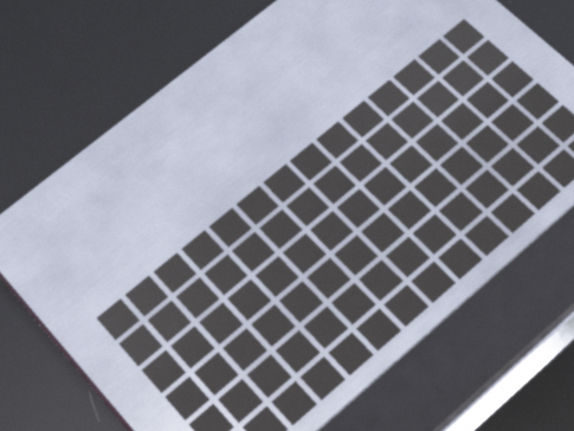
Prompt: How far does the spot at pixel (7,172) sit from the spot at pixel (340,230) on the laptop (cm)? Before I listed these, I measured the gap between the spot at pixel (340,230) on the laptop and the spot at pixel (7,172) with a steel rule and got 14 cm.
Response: 14 cm.

